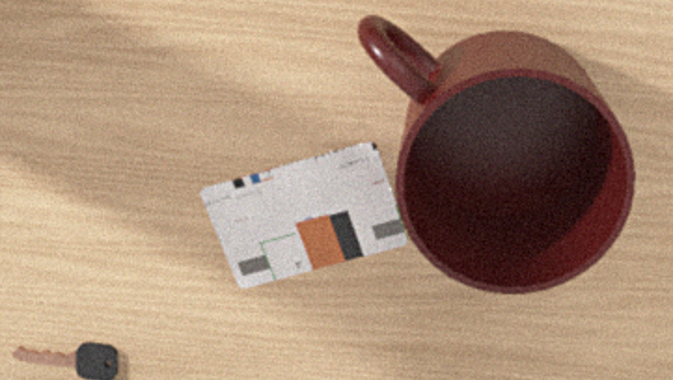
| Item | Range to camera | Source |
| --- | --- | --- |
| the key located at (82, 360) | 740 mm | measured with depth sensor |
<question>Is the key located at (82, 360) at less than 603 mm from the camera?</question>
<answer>no</answer>
